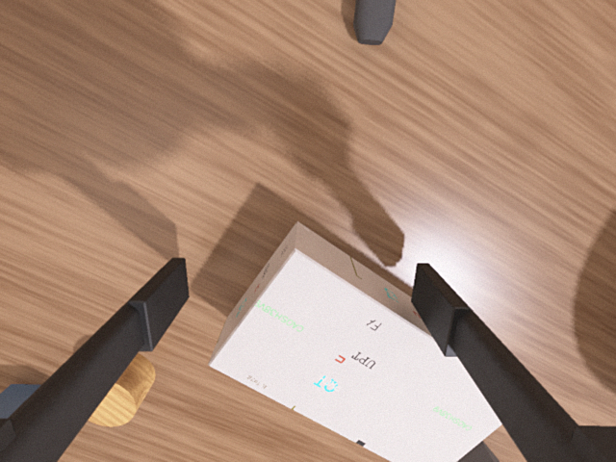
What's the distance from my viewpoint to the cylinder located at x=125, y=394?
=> 16.4 cm
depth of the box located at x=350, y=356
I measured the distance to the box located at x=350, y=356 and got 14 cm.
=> 14 cm
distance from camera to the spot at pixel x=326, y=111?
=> 14.2 cm
